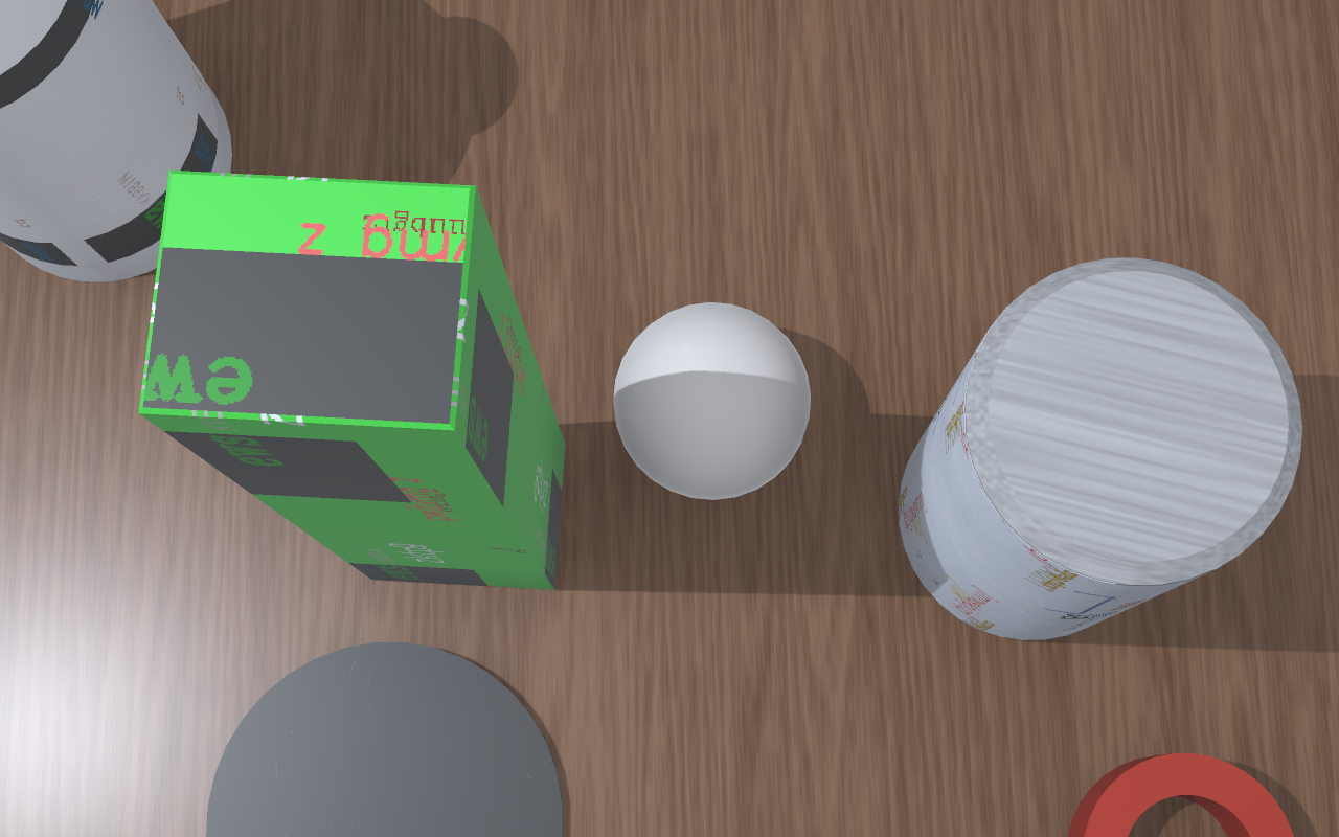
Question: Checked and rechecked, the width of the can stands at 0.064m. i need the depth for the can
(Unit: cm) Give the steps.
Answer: Actual span ~ 6.4 cm (given)
Opposite edges: (1022, 294), (1158, 594)
Span in pixels = sqrt((1158 - 1022)**2 + (594 - 294)**2) = 329 px
Focal length ~ 1750 px
Distance = focal length * actual span / span in pixels = 1750 * 6.4 / 329 = 34.0 cm
